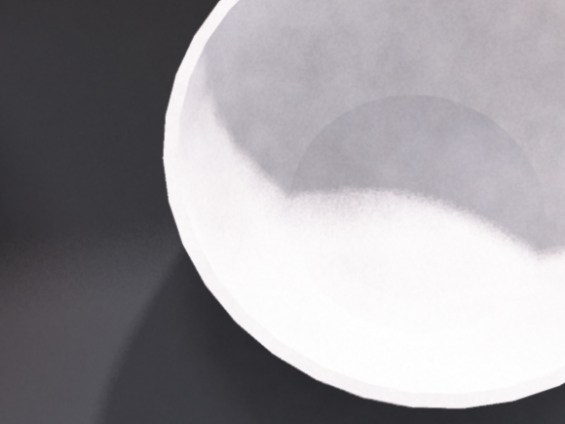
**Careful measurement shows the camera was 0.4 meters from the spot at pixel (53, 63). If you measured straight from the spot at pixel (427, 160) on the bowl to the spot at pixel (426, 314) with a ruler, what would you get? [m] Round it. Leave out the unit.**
0.04

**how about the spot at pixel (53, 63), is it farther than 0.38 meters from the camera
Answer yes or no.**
yes

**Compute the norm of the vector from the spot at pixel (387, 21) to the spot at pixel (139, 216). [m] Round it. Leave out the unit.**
0.08

